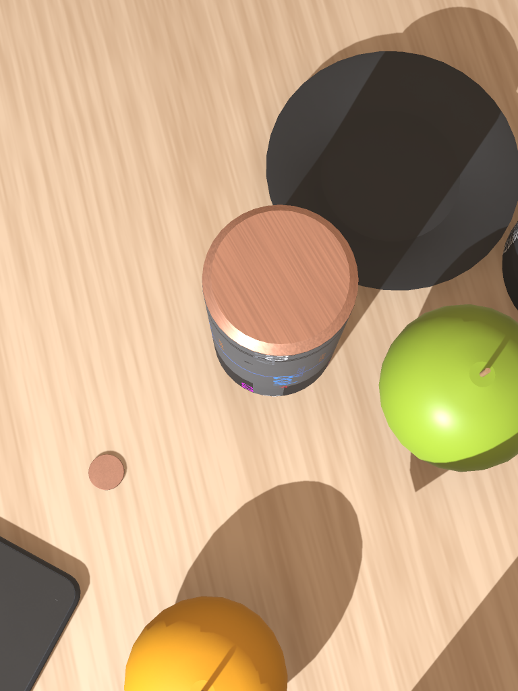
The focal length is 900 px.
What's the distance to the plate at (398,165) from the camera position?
Roughly 51.3 cm.
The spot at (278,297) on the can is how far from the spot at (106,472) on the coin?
My estimate is 16.2 cm.
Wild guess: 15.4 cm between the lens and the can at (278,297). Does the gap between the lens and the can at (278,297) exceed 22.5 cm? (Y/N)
Y
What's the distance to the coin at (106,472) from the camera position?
47.9 cm, roughly.
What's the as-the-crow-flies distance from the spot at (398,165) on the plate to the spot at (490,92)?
Roughly 7.3 cm.
